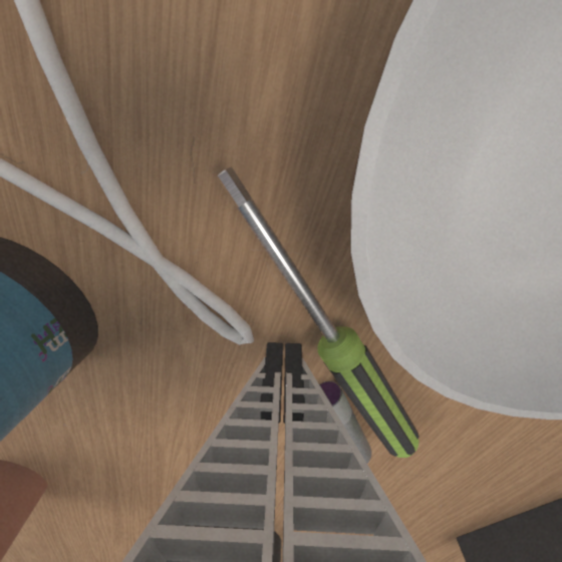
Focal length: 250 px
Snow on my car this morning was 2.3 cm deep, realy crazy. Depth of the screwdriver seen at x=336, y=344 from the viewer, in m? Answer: 0.09 m
